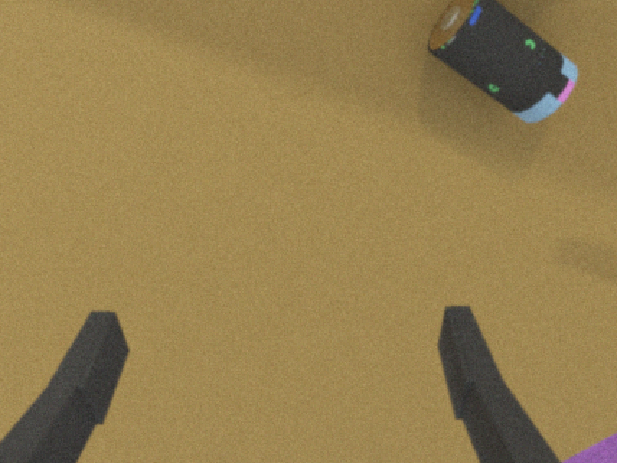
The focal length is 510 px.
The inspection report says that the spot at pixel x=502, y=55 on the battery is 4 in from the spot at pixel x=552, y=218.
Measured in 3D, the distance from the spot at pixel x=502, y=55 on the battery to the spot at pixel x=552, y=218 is 4 in.
